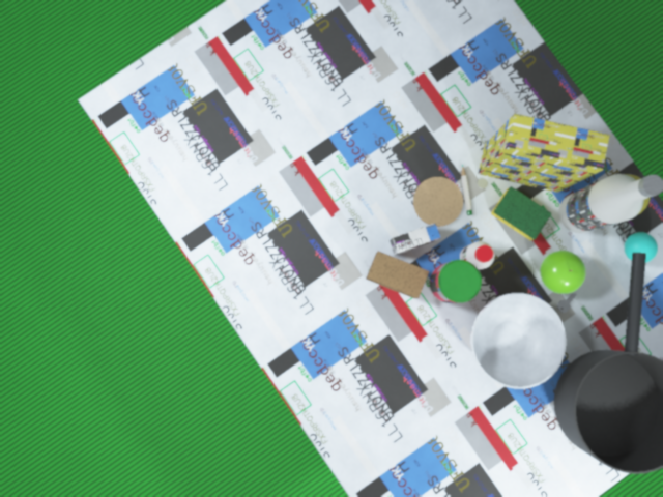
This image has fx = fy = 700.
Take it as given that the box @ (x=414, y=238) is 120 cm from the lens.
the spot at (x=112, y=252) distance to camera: 186.1 cm.
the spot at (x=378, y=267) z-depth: 120.5 cm.
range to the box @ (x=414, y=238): 120 cm.
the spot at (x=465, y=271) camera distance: 115.5 cm.
